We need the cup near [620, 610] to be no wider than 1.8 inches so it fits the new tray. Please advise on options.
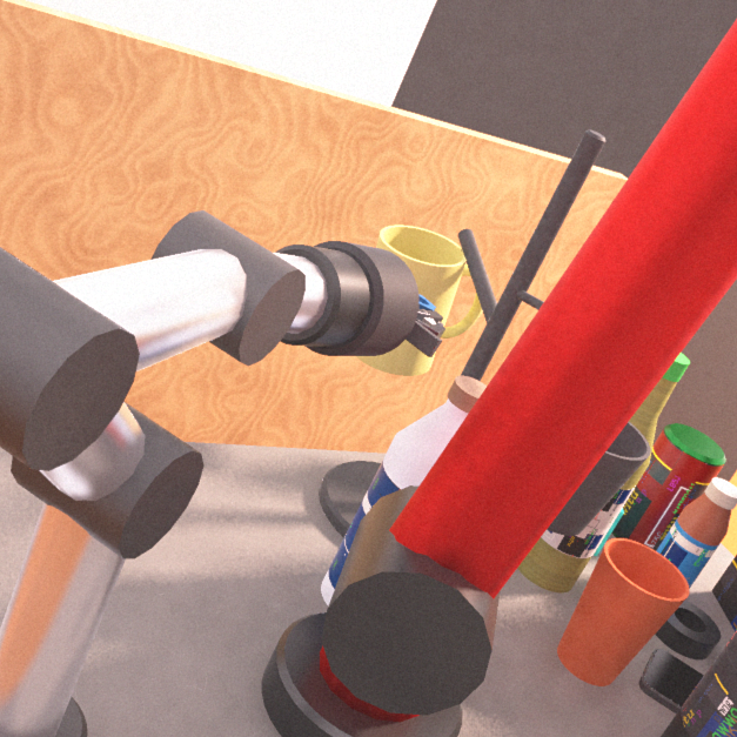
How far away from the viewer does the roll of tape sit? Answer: Its depth is about 40 inches.
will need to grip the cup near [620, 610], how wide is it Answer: I'd say 2.5 inches.
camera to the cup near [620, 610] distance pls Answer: It's about 34.7 inches away.
